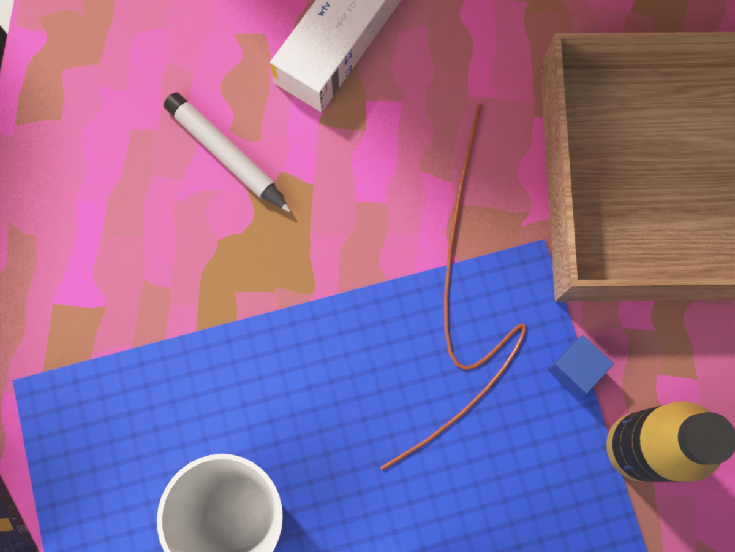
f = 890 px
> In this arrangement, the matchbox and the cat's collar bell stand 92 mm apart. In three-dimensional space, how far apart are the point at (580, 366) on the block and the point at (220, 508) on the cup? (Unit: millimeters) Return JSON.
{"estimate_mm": 275}
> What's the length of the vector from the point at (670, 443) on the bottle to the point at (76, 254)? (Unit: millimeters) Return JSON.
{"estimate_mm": 445}
